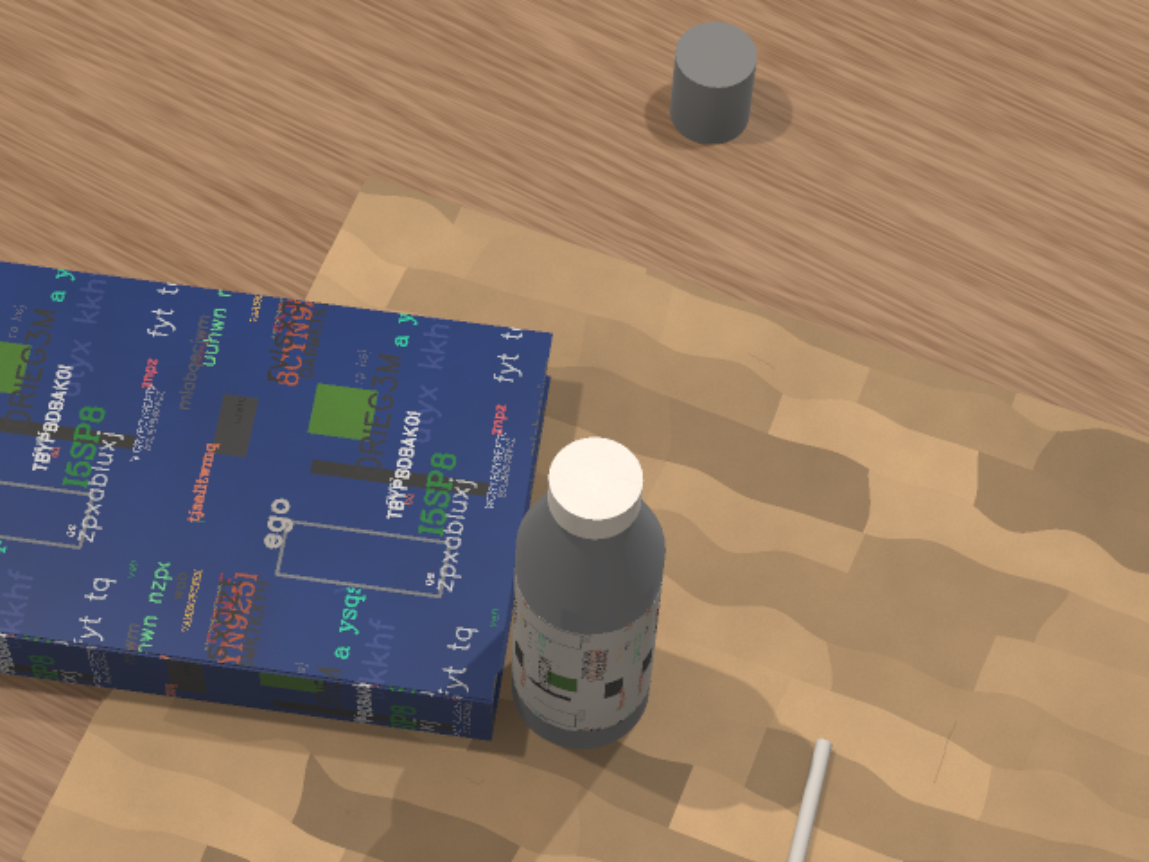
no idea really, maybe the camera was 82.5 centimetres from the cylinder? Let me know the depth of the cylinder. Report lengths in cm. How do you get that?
Real span ≈ 4.8 cm
Edge pixels: (706, 144), (719, 23)
Span in pixels = sqrt((719 - 706)^2 + (144 - 23)^2) = 122 px
Focal length ≈ 3240 px
Distance from the camera = focal length * real span / span in pixels = 3240 * 4.8 / 122 = 127.5 cm
